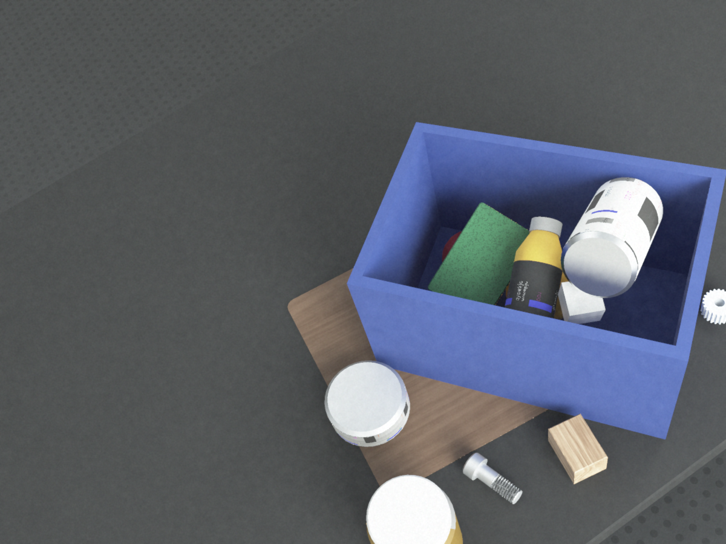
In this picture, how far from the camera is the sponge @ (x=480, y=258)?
86.5 centimeters

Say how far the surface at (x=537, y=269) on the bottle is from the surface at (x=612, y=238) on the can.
10.1 centimeters

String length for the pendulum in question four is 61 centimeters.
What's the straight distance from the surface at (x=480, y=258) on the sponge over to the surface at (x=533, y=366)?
12.9 centimeters

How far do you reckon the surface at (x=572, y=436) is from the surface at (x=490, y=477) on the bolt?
8.7 centimeters

